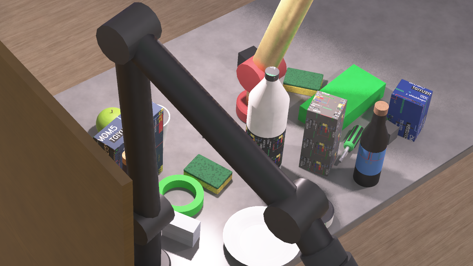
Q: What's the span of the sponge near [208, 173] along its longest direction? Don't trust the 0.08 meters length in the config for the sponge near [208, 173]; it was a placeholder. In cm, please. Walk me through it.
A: Distance ≈ 231.5 cm
Edge pixels: (189, 163), (226, 184)
Size in pixels = √((226 - 189)² + (184 - 163)²) = 43 px
Focal length ≈ 1020 px
Actual size = distance · size in pixels / focal length = 231.5 · 43 / 1020 = 9.8 cm
